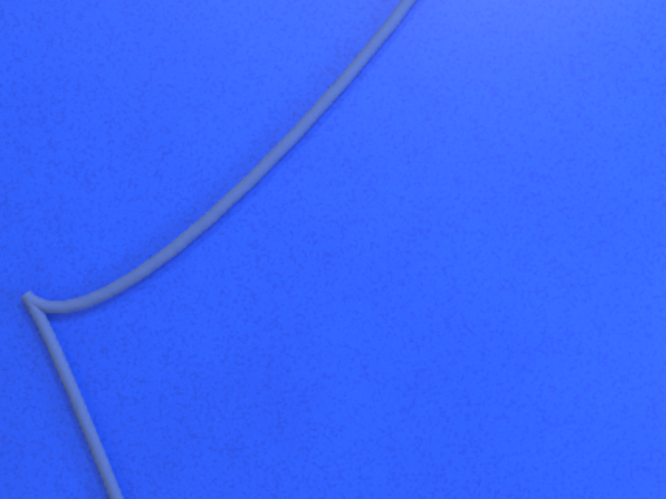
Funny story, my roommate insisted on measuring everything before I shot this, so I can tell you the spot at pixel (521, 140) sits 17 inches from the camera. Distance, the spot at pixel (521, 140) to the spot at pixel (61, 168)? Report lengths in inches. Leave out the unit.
9

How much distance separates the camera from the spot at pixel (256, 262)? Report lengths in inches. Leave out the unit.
17

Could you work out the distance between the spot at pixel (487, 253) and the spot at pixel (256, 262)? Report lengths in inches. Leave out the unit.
4

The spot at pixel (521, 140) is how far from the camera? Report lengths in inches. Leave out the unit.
17

